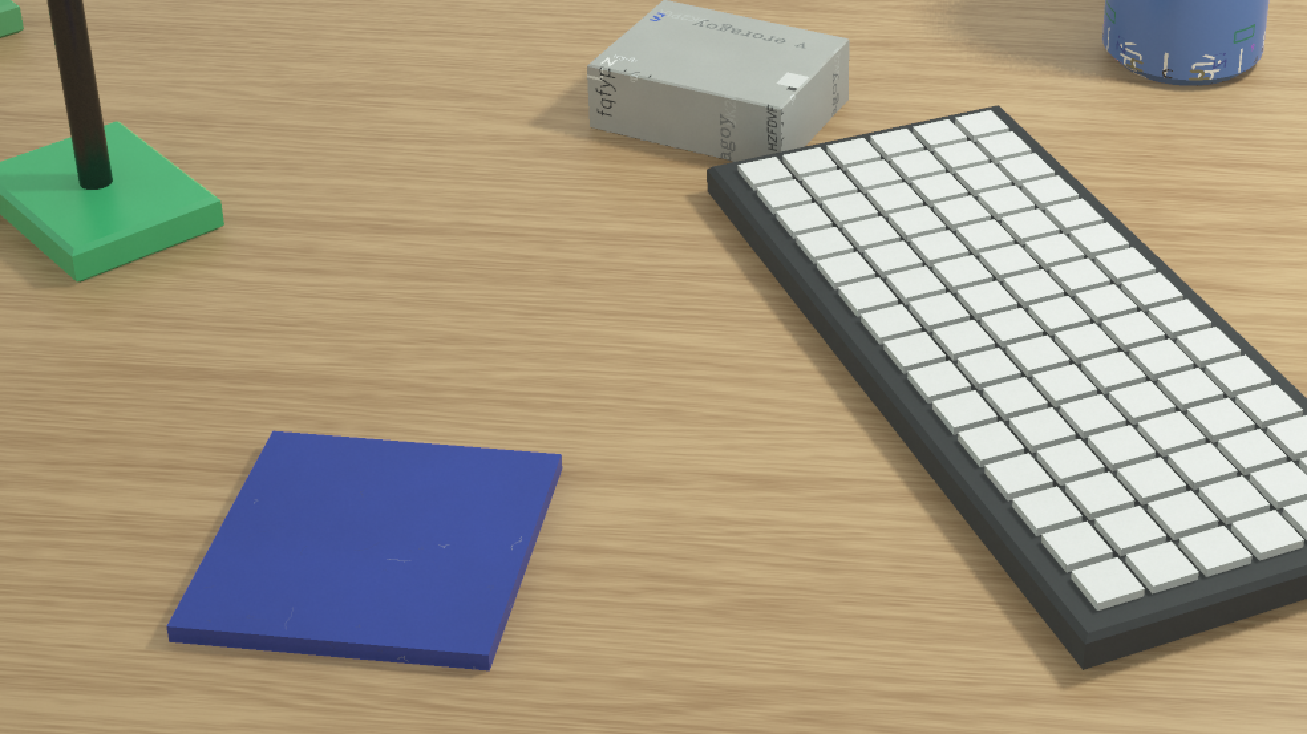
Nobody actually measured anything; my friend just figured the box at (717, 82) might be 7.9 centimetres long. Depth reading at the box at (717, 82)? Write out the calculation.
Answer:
True size ≈ 10.2 cm
Edges: (596, 58), (837, 110)
Size in pixels = sqrt((837 - 596)^2 + (110 - 58)^2) = 247 px
Focal length ≈ 2370 px
Depth = focal length * true size / size in pixels = 2370 * 10.2 / 247 = 97.9 cm
